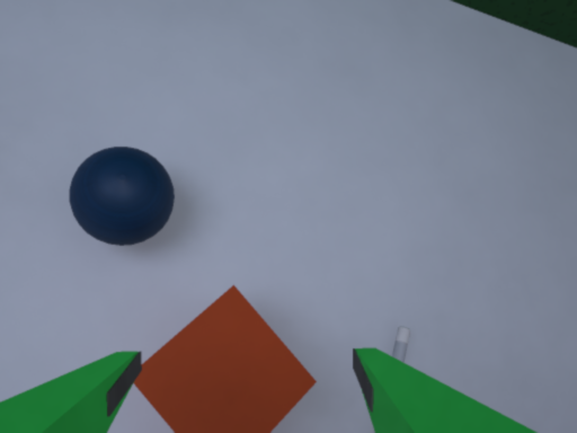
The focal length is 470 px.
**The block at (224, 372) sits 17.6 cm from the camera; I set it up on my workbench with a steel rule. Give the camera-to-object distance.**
17.6 cm

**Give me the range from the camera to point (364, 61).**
31.1 cm

